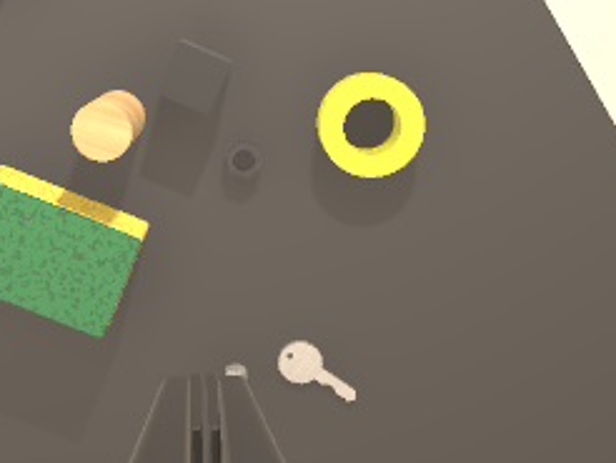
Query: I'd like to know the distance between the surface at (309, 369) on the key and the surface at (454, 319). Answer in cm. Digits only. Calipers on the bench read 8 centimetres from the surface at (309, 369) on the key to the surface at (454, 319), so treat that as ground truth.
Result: 8
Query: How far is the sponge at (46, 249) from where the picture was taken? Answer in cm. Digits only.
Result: 35
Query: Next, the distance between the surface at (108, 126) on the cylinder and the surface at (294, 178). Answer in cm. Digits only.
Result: 10
